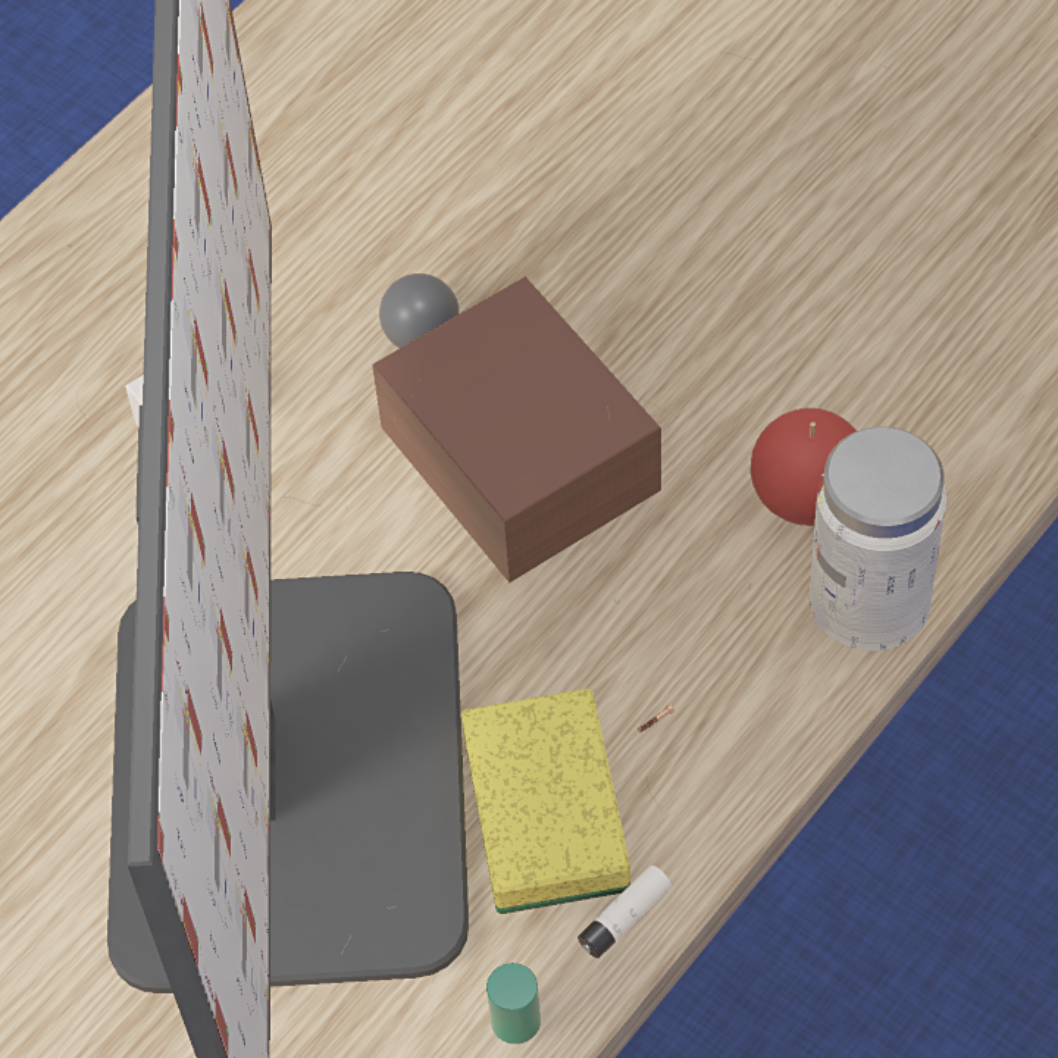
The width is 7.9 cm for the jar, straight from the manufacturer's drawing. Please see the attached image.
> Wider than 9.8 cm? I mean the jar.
No.
